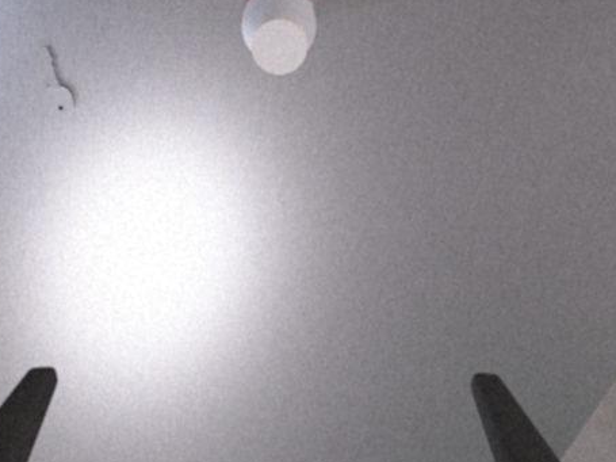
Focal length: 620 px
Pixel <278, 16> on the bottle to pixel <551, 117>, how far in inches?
approx. 11 inches
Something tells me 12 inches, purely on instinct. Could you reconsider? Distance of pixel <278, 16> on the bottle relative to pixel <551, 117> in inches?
approx. 11 inches
